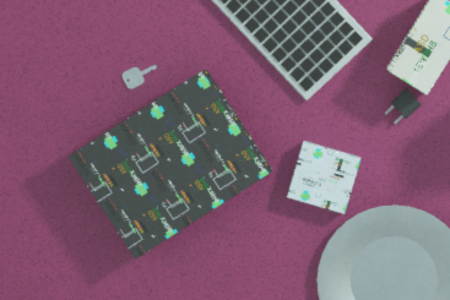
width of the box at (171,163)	0.7 feet.
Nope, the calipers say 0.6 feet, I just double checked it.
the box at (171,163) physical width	0.6 feet.
